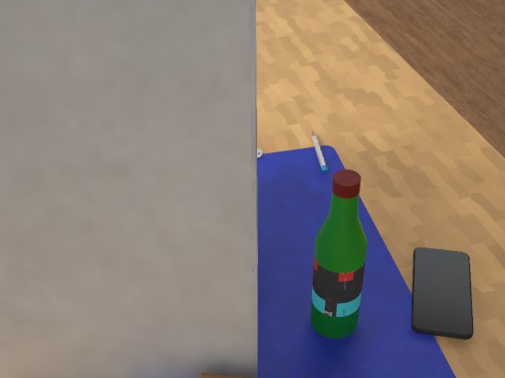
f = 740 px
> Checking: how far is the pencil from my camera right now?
Relative to the camera, the pencil sits at a depth of 1219mm.
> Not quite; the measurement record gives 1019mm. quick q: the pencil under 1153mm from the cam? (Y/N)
Y.
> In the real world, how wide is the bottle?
The true width of the bottle is 48mm.
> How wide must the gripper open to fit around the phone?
The width of the phone is 63mm.
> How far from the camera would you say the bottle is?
Along the camera's viewing axis, the bottle is 708mm out.
